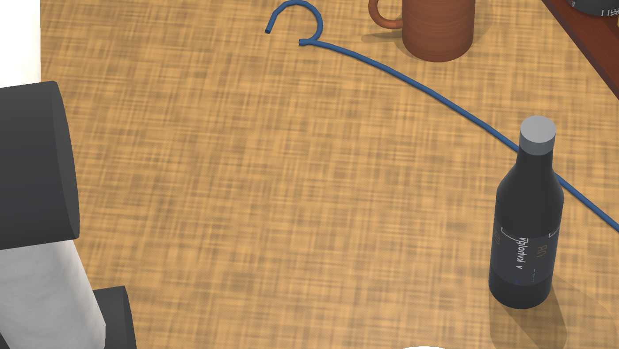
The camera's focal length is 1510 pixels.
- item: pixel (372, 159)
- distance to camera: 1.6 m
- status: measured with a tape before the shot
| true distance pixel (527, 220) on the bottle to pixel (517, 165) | 0.055 m |
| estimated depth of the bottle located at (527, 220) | 1.365 m |
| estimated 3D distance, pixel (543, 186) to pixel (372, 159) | 0.291 m |
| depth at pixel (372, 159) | 1.6 m |
